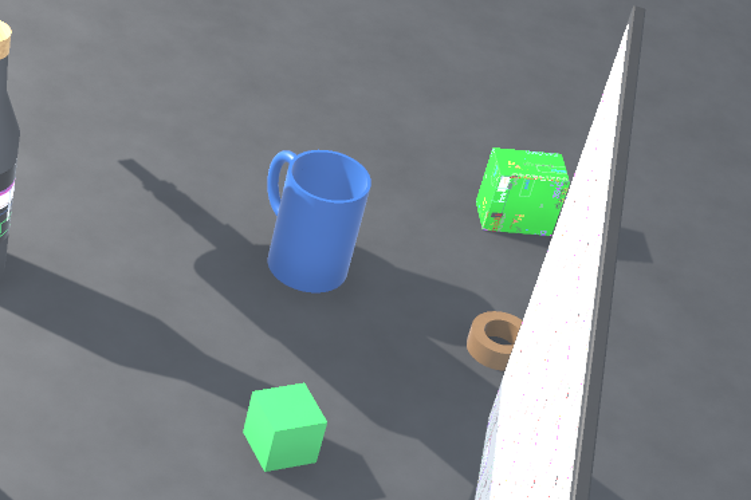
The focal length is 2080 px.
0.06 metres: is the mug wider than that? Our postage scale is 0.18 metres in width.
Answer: yes
